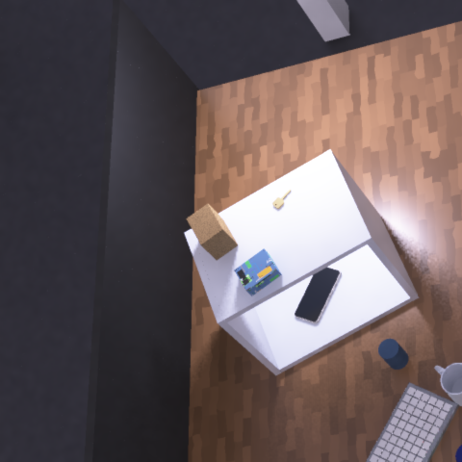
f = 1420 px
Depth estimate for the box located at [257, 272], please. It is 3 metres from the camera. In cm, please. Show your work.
Depth ≈ 300.0 cm (from the question)
So the depth is 300.0 cm.
